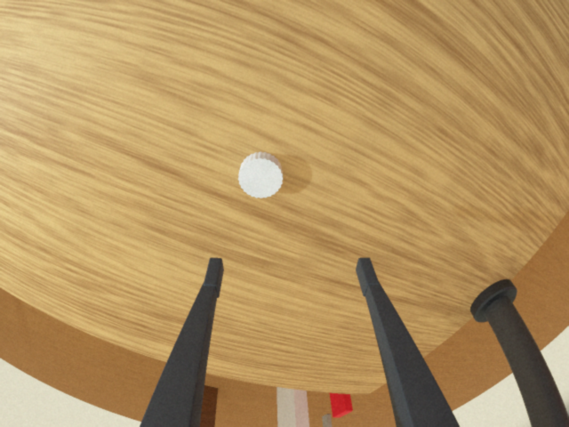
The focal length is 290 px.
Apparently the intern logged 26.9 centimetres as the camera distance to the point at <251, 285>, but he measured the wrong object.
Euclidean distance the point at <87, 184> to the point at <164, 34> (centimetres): 16.8
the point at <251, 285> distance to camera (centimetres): 32.7
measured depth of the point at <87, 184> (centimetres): 24.5
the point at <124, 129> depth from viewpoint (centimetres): 21.9
